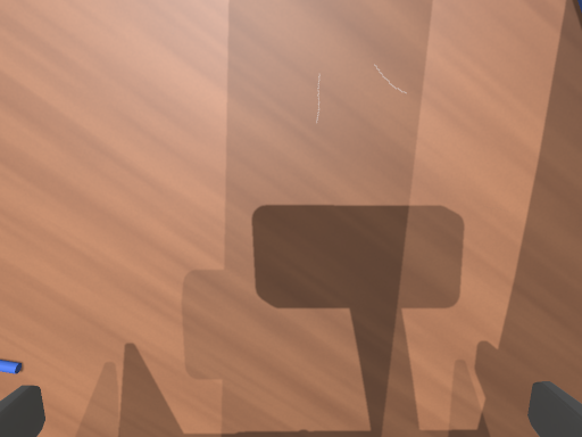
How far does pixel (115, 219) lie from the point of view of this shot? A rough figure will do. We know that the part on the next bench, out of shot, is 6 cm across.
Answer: Somewhere near 12 cm.
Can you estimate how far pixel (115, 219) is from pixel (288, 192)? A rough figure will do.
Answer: 5 cm or so.
